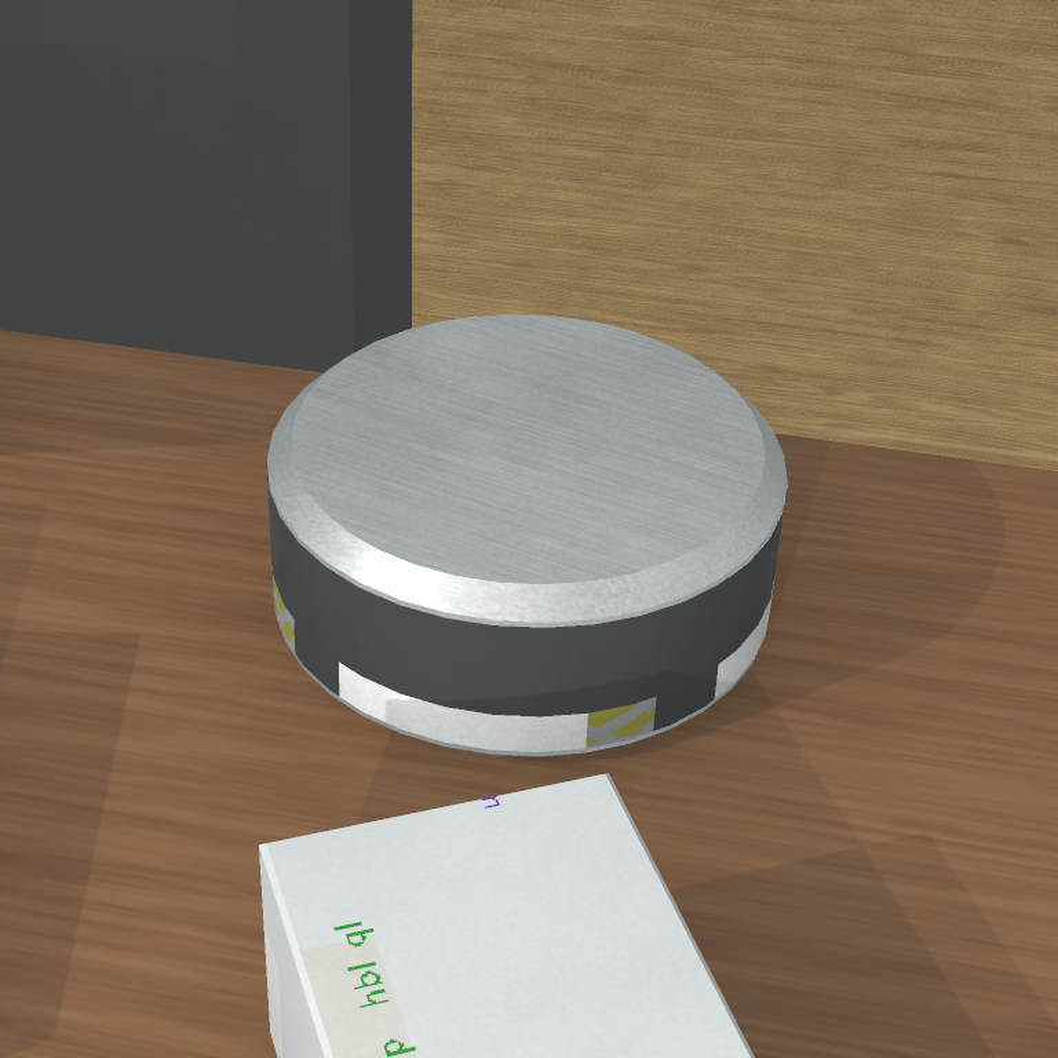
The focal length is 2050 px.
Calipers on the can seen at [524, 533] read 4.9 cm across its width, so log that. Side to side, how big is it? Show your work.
Actual size = 4.9 cm (given)
Answer: 4.9 cm
